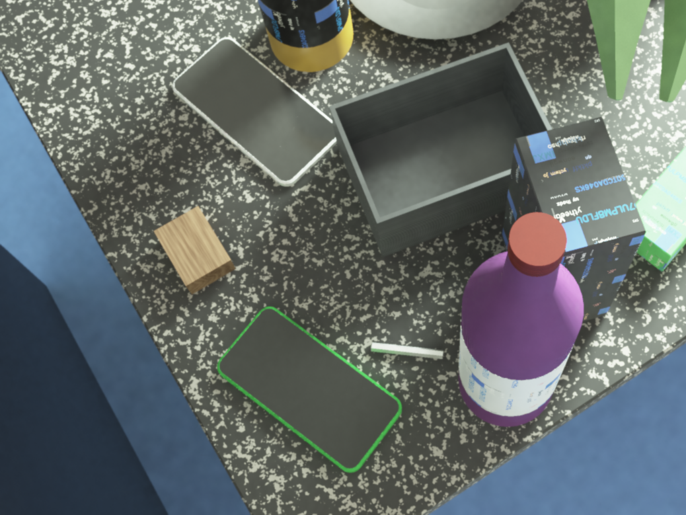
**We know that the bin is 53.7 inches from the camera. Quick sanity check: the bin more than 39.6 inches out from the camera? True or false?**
true

